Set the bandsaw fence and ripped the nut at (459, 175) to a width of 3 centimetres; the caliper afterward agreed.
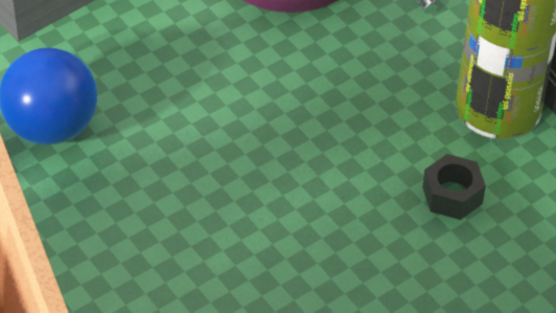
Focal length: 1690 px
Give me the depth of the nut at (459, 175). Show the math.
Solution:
Real size: about 3.0 cm, as given
Opposite edges: (423, 178), (483, 194)
Size in the image = sqrt((483 - 423)^2 + (194 - 178)^2) = 62 px
Distance from the camera = focal length * real size / size in the image = 1690 * 3.0 / 62 = 81.8 cm
